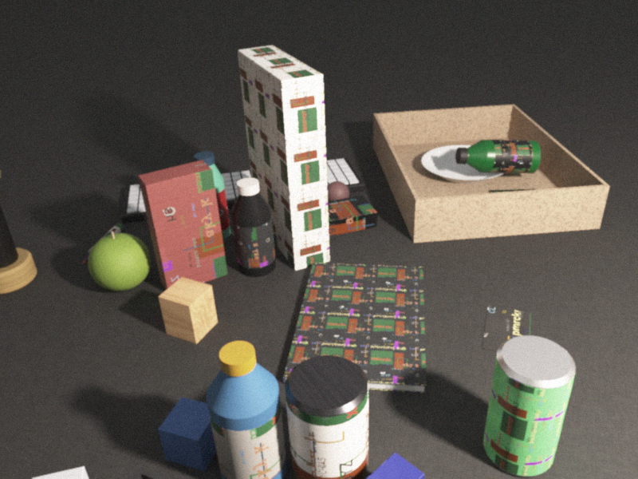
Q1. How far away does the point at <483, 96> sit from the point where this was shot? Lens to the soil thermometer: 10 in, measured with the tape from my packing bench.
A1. Close to 59.9 in.

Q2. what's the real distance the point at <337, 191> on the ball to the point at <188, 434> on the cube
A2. 21.6 in or so.

